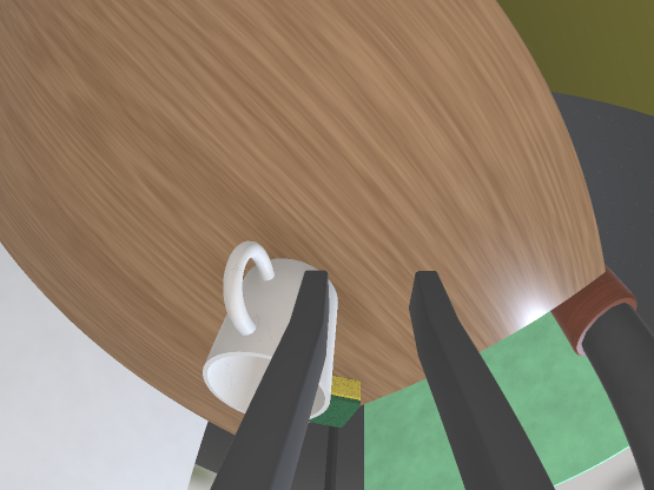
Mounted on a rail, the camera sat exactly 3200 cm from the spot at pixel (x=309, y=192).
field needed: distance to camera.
3200 cm can't be right. It looks like about 18.7 cm.
